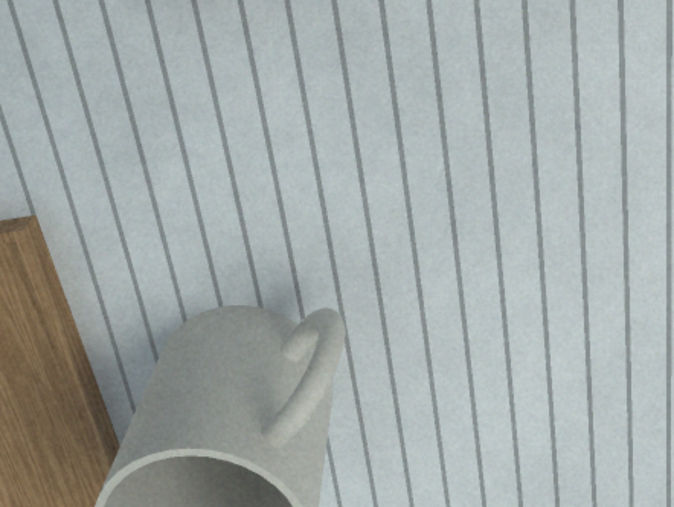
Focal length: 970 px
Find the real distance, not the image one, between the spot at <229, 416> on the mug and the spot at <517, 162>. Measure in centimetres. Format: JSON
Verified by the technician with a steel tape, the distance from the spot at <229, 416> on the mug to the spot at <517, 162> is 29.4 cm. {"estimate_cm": 29.4}
